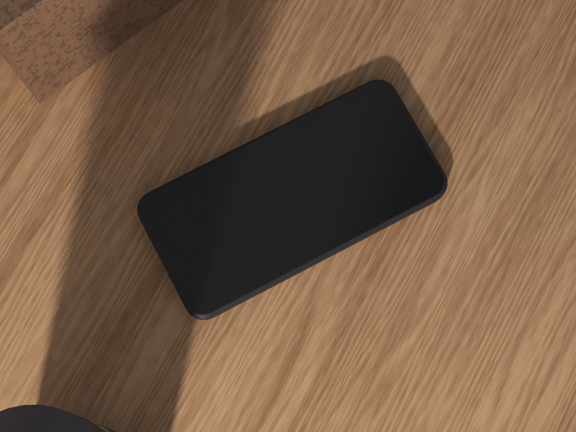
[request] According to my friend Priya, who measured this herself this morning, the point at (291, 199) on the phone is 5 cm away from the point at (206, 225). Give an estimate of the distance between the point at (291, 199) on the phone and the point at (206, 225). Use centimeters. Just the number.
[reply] 5
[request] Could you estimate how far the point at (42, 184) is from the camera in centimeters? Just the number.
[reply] 64
